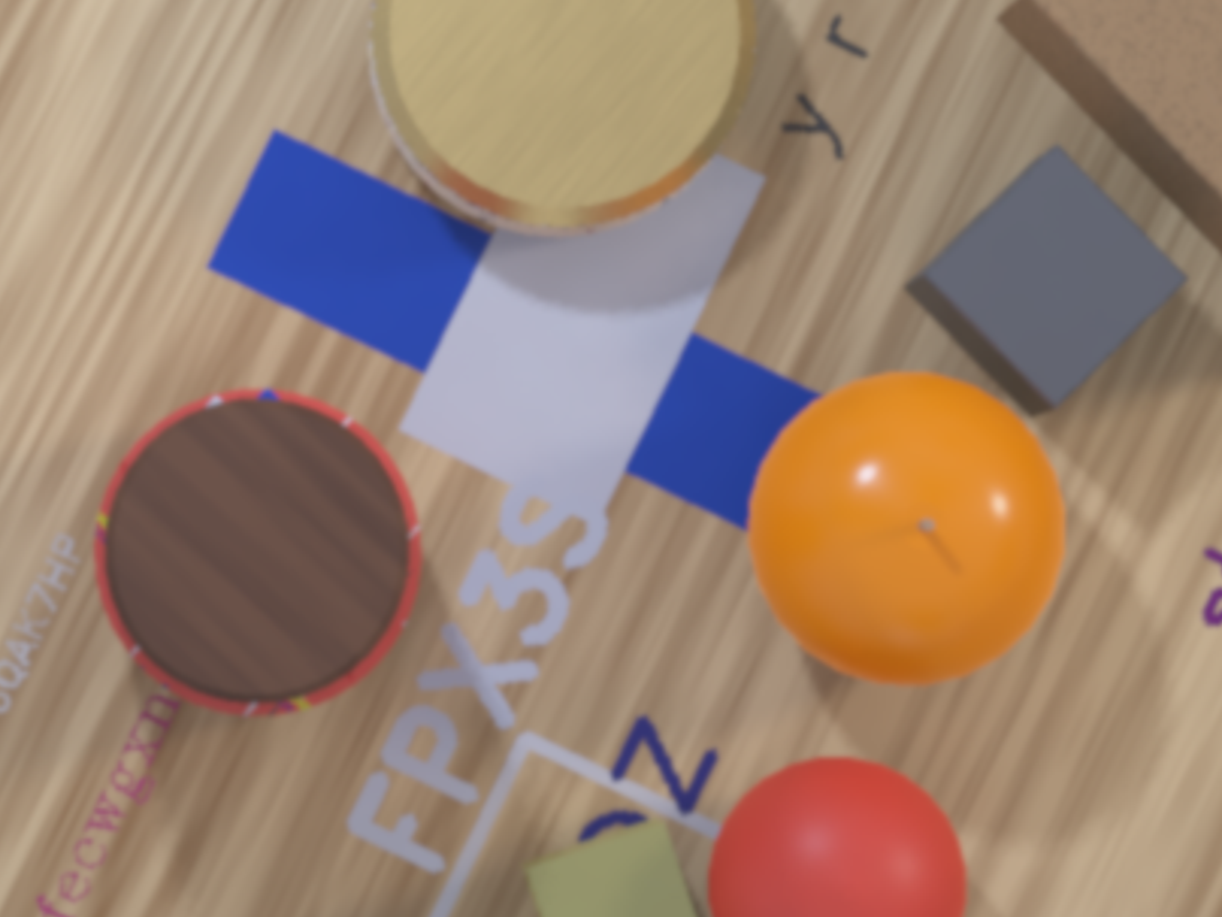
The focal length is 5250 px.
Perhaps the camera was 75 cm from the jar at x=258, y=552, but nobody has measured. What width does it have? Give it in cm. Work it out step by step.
Distance ≈ 108.3 cm
Edge pixels: (143, 437), (374, 668)
Span in pixels = sqrt((374 - 143)^2 + (668 - 437)^2) = 327 px
True span = distance * span in pixels / focal length = 108.3 * 327 / 5250 = 6.7 cm
